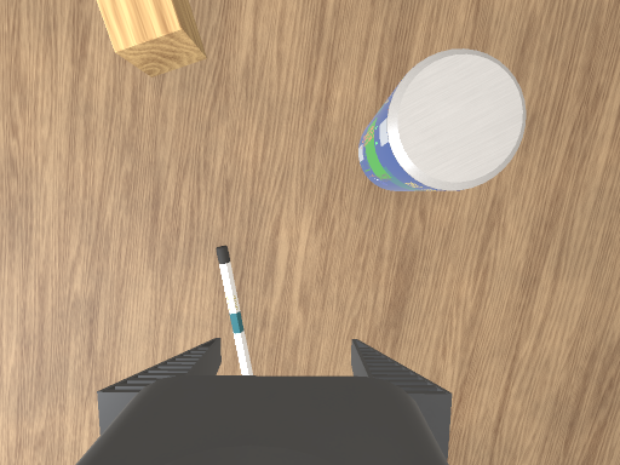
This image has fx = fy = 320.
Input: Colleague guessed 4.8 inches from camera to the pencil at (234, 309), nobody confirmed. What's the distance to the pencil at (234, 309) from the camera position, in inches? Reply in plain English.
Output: The pencil at (234, 309) is at a depth of 11.1 inches.
